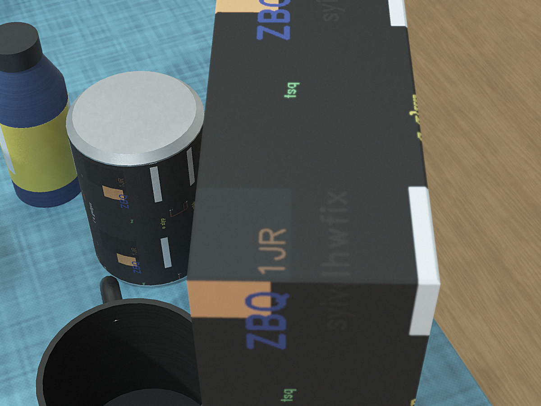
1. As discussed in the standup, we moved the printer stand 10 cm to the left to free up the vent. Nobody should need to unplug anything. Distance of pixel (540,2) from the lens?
203.7 cm.
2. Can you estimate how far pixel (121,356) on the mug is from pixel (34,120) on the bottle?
Roughly 15.6 cm.
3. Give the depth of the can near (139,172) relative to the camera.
Depth: 46.7 cm.
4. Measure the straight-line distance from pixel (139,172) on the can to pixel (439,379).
Roughly 19.9 cm in a straight line.
